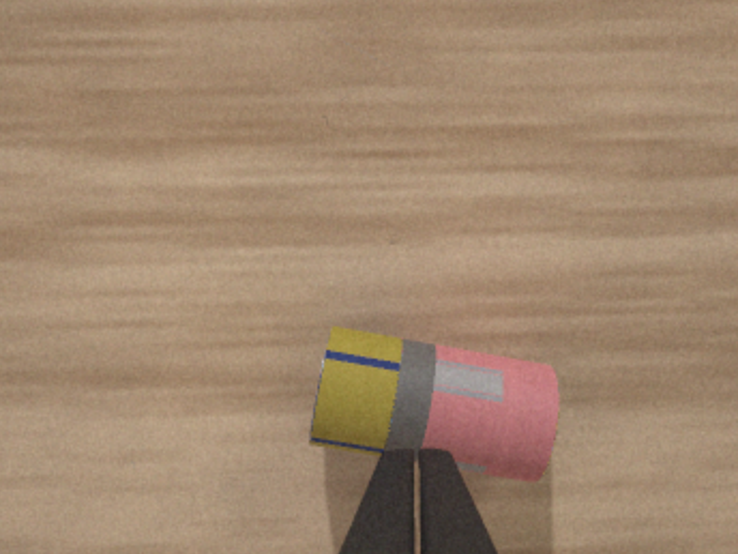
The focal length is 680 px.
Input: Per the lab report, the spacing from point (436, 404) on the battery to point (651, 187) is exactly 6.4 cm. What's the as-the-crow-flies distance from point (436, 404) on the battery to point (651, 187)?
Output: 6.4 cm.
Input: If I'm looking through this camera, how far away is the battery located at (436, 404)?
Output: 12 cm.
